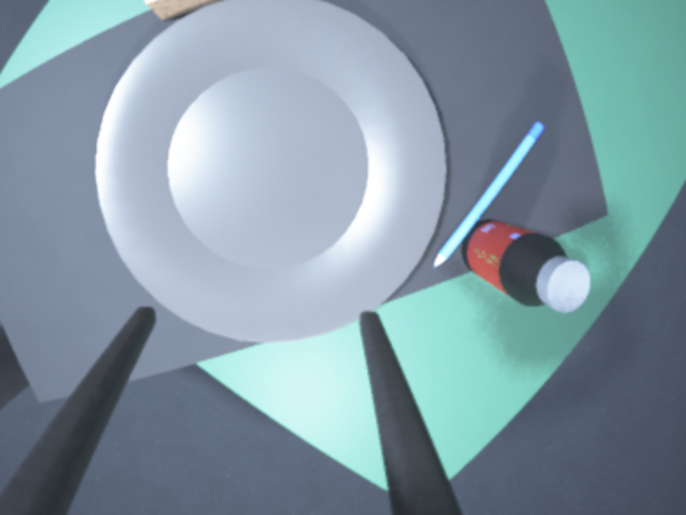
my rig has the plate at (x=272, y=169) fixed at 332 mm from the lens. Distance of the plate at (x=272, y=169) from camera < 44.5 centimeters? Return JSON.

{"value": true}

